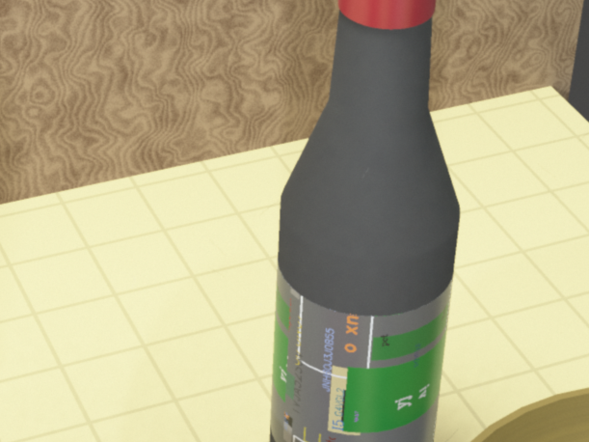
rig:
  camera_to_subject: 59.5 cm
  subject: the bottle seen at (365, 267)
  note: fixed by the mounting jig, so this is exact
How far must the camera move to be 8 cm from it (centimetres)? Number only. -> 51.5
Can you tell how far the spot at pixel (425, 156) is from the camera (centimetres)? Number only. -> 59
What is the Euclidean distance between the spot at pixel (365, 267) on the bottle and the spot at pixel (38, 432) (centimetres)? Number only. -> 19.8
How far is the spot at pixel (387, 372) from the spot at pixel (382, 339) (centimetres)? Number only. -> 1.6
